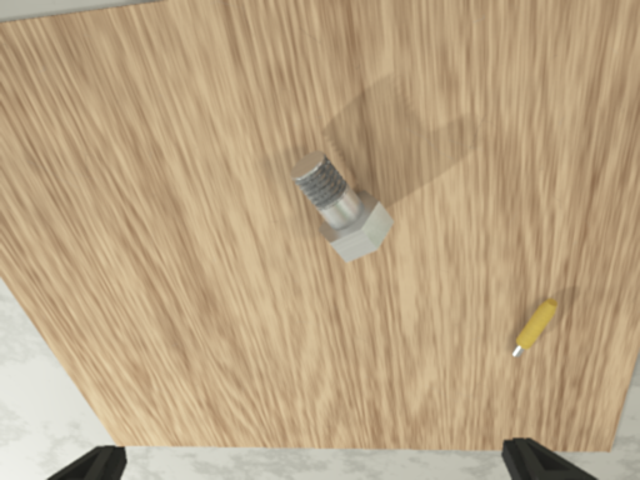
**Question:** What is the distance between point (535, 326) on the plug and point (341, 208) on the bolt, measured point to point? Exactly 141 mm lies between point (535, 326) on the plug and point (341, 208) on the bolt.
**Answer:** 141 mm

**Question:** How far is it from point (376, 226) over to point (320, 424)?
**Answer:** around 214 mm

